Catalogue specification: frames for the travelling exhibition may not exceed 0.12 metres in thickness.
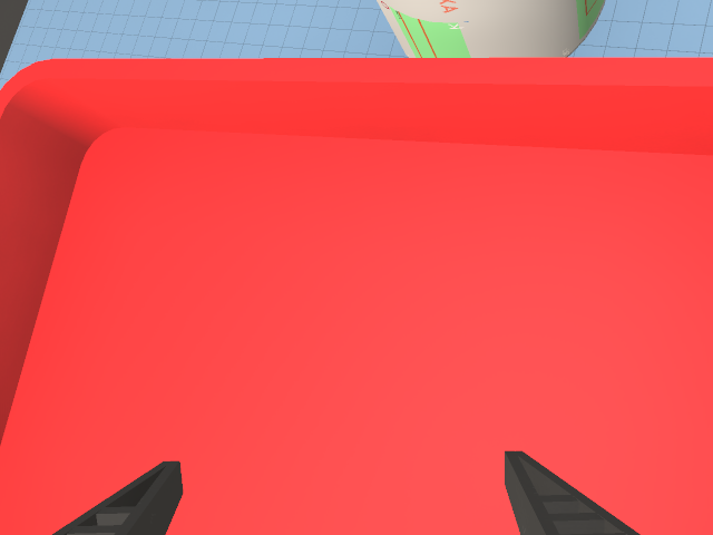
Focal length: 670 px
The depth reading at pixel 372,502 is 0.186 metres.
